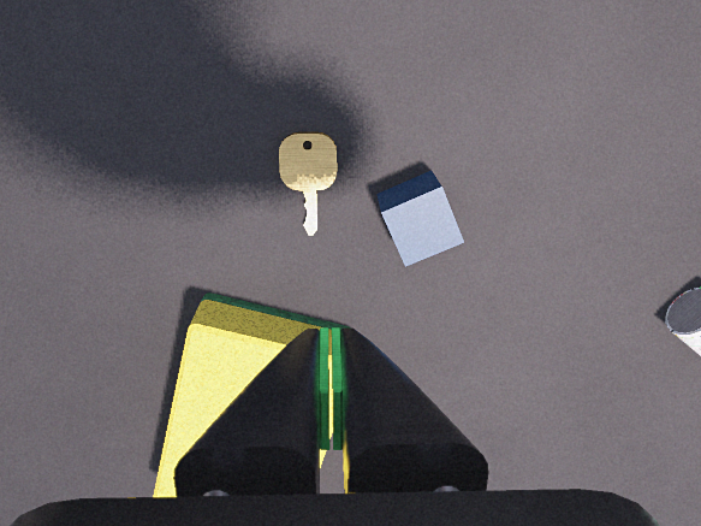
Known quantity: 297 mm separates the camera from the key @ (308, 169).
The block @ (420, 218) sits 281 mm from the camera.
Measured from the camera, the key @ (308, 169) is 297 mm away.
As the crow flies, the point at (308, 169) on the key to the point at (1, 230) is 176 mm.
